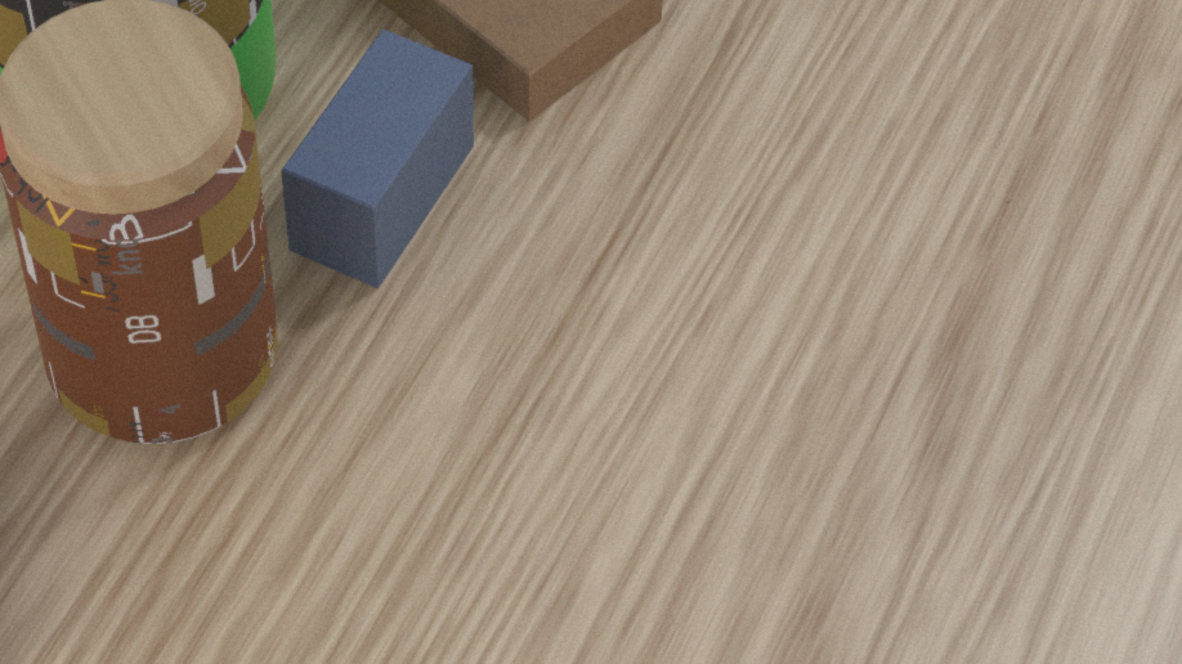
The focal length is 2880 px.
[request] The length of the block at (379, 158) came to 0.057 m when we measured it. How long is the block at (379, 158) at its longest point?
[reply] 0.057 m
